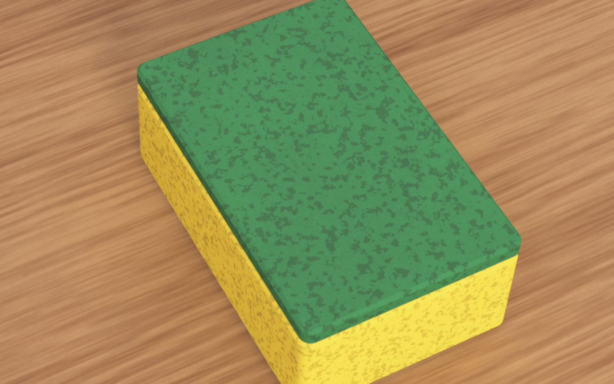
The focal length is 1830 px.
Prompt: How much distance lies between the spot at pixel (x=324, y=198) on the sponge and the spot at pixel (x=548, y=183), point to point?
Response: 0.089 metres

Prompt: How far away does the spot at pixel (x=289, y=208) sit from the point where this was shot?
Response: 0.485 metres

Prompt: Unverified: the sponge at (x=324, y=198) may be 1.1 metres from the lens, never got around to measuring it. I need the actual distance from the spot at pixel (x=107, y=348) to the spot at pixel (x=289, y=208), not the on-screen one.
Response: 0.066 metres

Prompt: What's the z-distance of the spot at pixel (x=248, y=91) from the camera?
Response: 0.509 metres

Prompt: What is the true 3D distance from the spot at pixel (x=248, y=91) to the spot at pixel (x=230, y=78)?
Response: 0.007 metres

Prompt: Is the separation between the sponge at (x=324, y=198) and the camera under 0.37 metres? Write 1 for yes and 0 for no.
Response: 0

